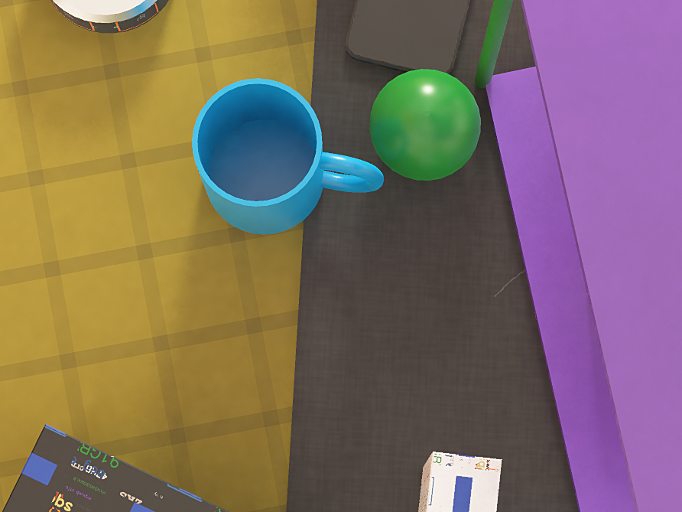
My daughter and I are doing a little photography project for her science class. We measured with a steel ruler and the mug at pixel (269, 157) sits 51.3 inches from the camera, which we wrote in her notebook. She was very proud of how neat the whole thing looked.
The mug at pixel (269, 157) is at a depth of 51.3 inches.
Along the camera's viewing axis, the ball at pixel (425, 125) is 49.1 inches out.
